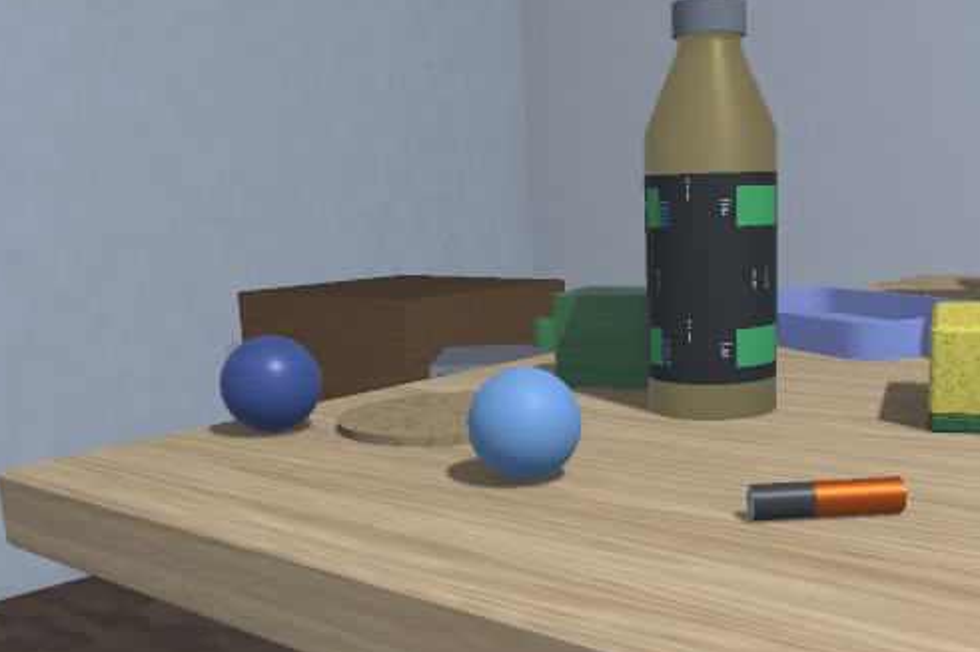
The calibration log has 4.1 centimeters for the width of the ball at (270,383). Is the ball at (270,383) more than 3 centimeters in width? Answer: Yes.
